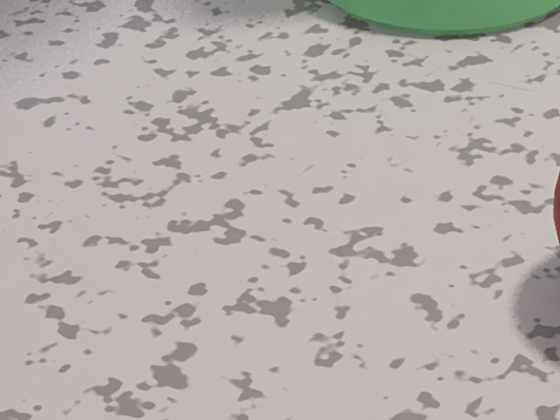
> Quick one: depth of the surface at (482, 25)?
It's about 60 cm away.
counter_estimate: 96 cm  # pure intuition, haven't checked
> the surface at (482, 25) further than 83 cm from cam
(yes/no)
no
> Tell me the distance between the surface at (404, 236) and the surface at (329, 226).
Roughly 2 cm.
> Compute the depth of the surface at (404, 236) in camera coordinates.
50 cm.
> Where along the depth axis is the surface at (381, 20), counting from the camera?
Maybe 60 cm.
